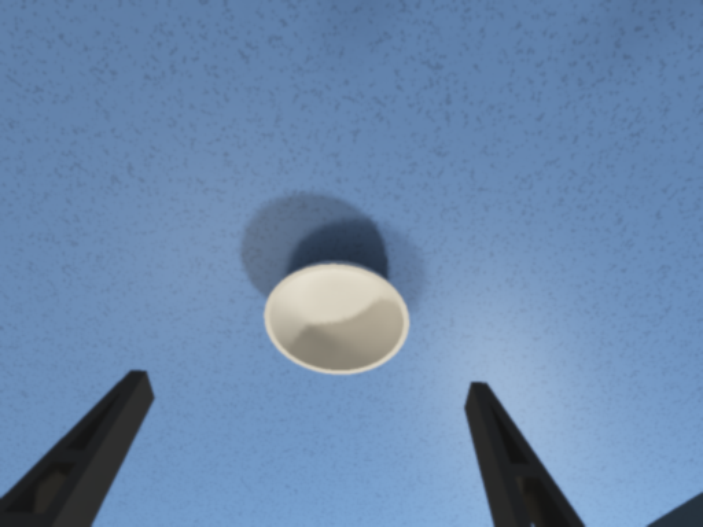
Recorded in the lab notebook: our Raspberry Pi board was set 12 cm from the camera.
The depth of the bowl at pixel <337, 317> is 26 cm.
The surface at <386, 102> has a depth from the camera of 19 cm.
